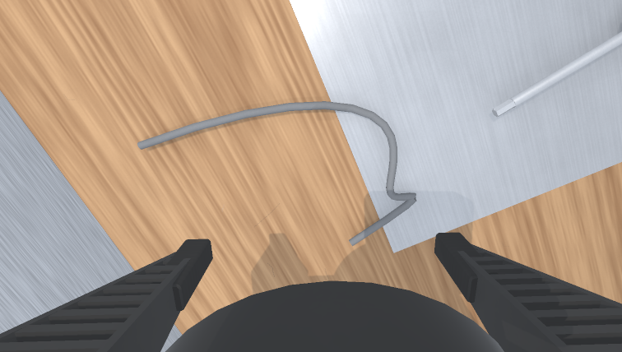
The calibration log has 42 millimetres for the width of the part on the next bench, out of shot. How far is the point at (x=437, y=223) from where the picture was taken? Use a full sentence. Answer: Seen from the camera, the point at (x=437, y=223) lies at a depth of 190 millimetres.
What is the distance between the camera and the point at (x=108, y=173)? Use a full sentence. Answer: The camera sees the point at (x=108, y=173) at a depth of 180 millimetres.
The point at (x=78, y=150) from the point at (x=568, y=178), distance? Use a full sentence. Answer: The segment joining the point at (x=78, y=150) and the point at (x=568, y=178) has a length of 283 millimetres.
